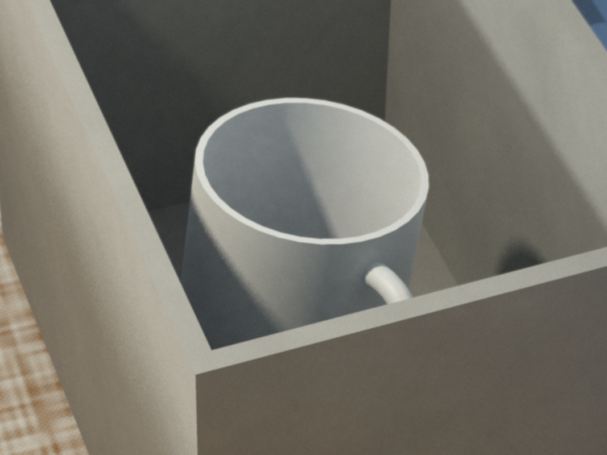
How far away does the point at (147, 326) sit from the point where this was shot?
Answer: Approximately 87.4 cm
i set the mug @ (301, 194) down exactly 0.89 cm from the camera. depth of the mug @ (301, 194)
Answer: That 0.89 cm doesn't fit this picture. I'd estimate 101.2 cm.
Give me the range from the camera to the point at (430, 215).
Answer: Approximately 115.9 cm
